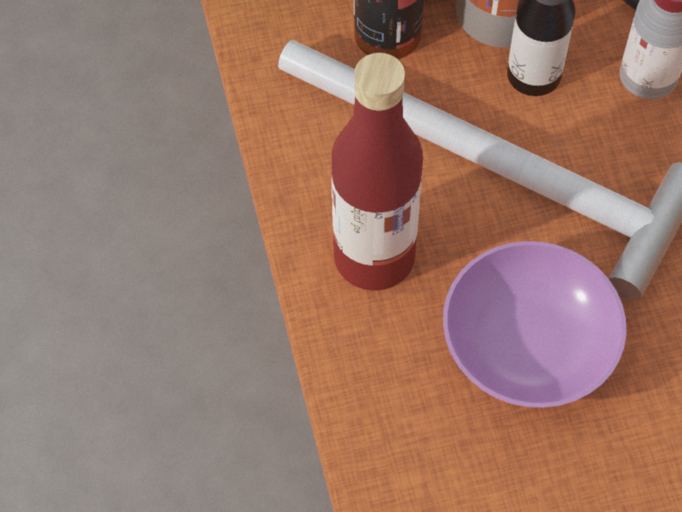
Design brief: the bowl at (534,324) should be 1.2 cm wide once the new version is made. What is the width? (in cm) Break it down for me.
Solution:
Distance: about 101.8 cm
Endpoints: (443, 324), (625, 324)
Apparent span = 625 - 443 = 182 px
Focal length: about 1470 px
Physical span = distance * apparent span / focal length = 101.8 * 182 / 1470 = 12.6 cm
